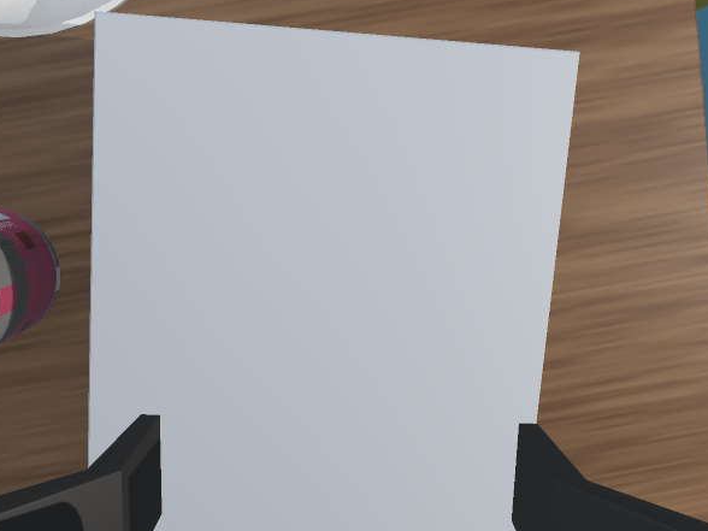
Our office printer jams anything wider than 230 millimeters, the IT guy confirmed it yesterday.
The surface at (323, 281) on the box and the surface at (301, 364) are 35 millimeters apart.
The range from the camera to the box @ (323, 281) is 274 millimeters.
